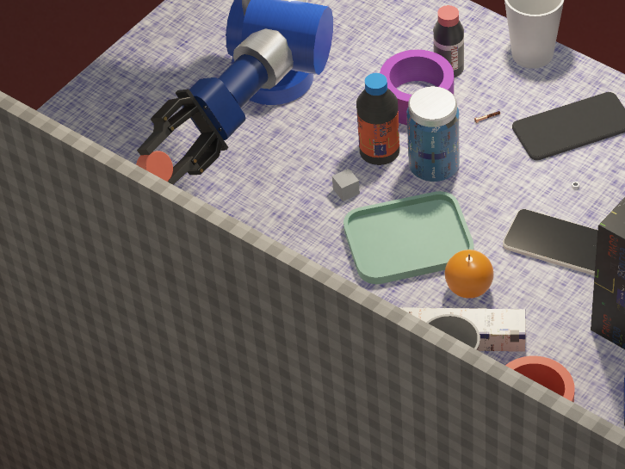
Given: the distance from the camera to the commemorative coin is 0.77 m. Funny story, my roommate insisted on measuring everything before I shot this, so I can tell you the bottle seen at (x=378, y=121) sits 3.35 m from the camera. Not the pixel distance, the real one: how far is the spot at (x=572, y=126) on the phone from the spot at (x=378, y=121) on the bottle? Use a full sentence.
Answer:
Between the spot at (x=572, y=126) on the phone and the spot at (x=378, y=121) on the bottle, the distance is 0.35 m.
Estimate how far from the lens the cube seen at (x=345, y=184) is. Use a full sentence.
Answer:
The distance from the camera to the cube seen at (x=345, y=184) is 3.36 m.
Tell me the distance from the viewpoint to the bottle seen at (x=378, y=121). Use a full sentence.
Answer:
The bottle seen at (x=378, y=121) has a depth from the camera of 3.35 m.
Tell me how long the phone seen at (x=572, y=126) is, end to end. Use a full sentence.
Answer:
The longest visible dimension of the phone seen at (x=572, y=126) is 0.2 m.
